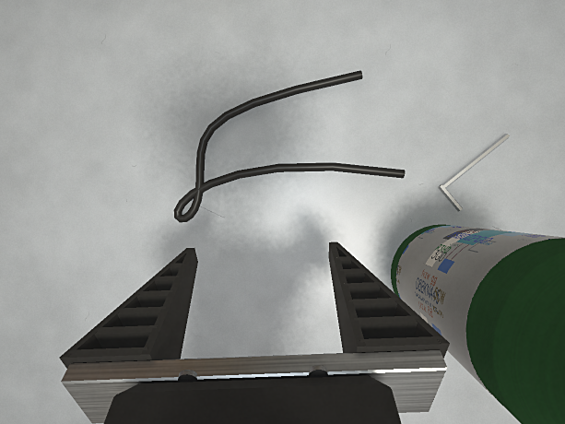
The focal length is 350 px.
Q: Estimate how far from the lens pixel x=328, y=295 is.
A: approx. 247 mm
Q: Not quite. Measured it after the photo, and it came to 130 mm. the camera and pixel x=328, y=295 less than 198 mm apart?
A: yes
